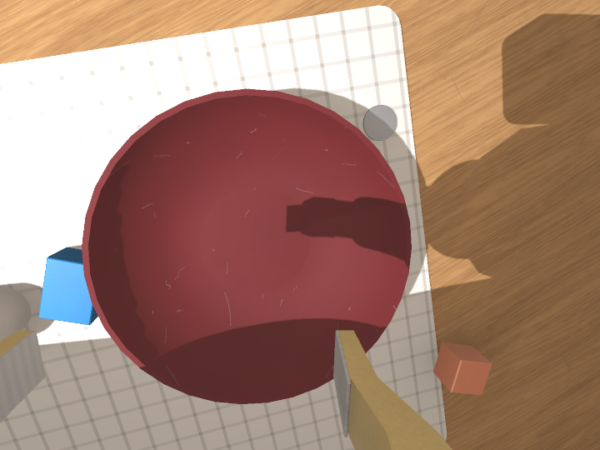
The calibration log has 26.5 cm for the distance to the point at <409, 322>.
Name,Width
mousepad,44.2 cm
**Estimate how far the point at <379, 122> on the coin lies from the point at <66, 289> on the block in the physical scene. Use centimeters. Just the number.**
21.4

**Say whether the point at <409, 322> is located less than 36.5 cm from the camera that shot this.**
Yes

